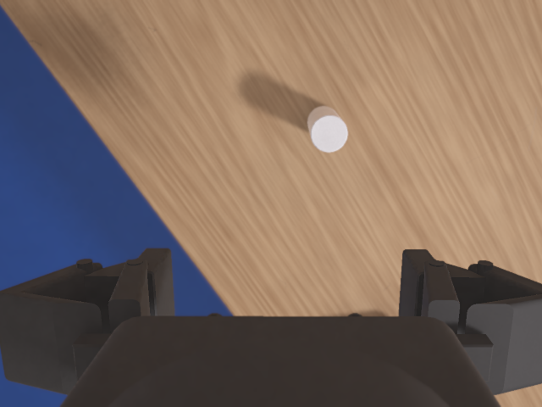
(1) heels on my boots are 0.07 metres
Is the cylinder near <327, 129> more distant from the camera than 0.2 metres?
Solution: Yes.
